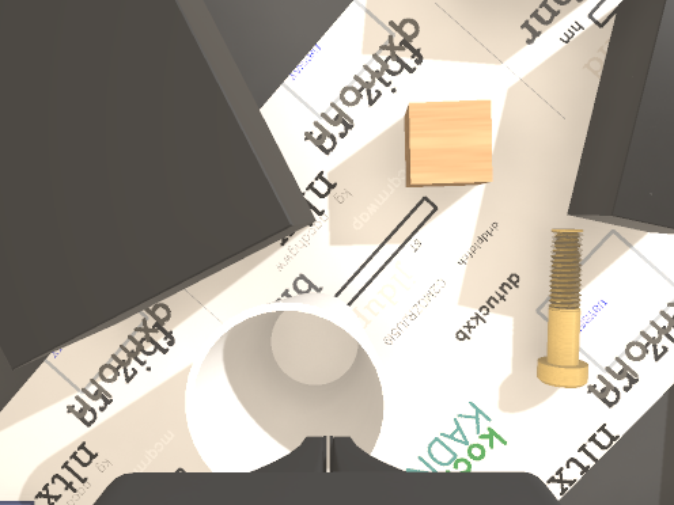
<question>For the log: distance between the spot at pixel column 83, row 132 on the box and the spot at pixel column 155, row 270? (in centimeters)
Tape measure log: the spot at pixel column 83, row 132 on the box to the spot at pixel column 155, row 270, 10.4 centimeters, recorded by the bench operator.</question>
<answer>10.4</answer>
